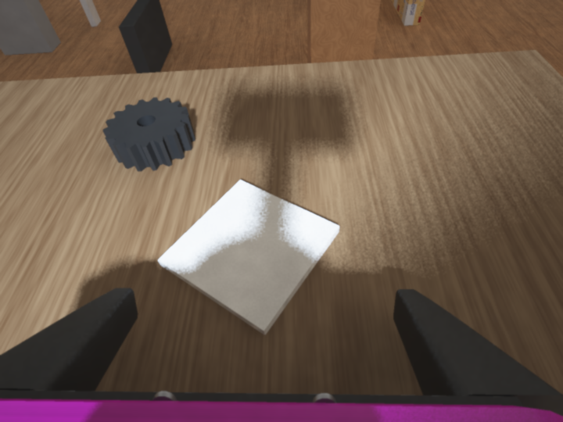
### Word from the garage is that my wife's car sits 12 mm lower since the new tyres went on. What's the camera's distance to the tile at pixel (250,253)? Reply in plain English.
About 158 mm from the camera.

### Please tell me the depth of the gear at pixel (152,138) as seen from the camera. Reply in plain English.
The camera is 195 mm from the gear at pixel (152,138).

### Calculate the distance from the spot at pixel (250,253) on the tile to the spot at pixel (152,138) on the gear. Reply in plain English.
90 mm

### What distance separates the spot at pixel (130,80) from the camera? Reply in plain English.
It's 274 mm away.

